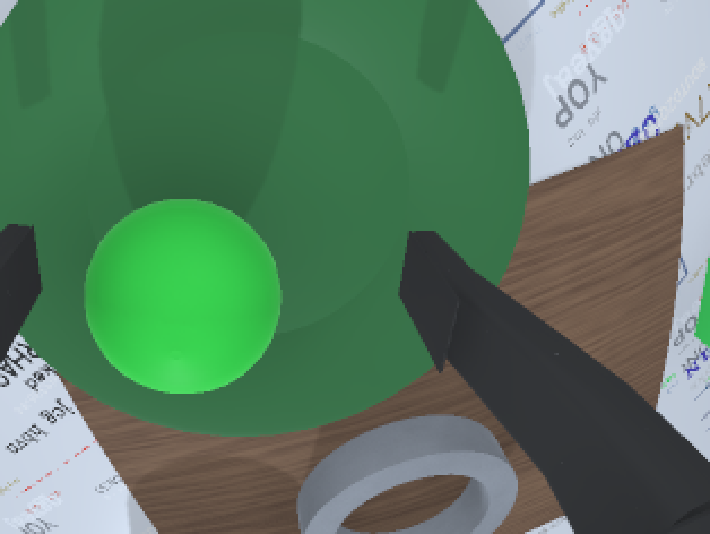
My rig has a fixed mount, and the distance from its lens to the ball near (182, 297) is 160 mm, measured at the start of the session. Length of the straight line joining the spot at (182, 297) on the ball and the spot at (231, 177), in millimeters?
73
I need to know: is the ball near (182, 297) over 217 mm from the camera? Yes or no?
No
